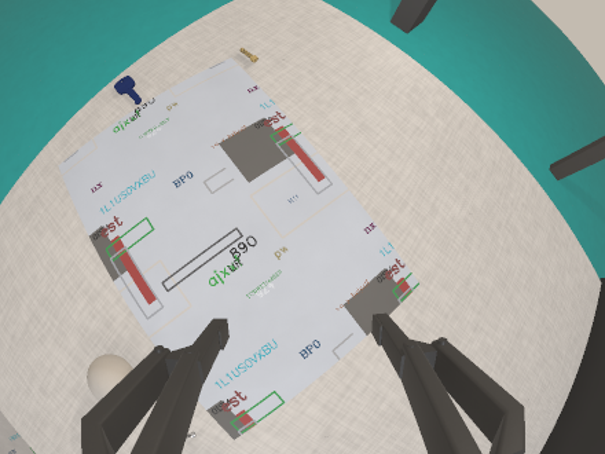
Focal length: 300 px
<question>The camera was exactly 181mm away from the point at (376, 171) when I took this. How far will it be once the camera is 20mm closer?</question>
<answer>It works out to 161mm.</answer>
